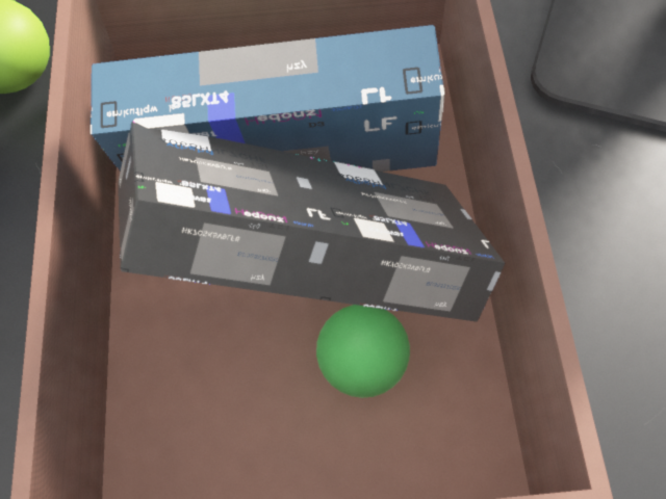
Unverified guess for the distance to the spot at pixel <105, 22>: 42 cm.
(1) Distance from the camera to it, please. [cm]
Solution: The range from the camera to the spot at pixel <105, 22> is 58.6 cm.
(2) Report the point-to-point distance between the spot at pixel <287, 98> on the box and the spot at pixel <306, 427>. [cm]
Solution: Straight-line distance, the spot at pixel <287, 98> on the box to the spot at pixel <306, 427>: 19.7 cm.
